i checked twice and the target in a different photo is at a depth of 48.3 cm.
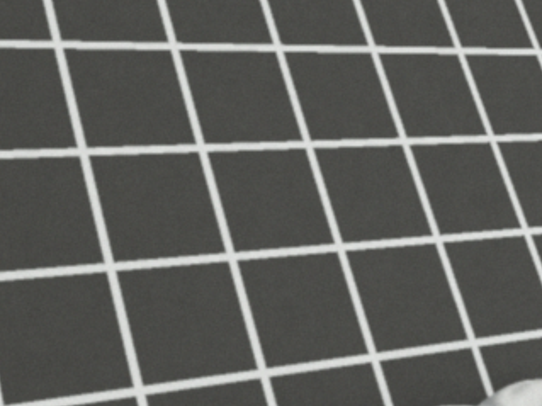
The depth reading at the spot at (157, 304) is 24.6 cm.
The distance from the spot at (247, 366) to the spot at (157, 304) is 2.4 cm.
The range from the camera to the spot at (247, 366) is 24.7 cm.
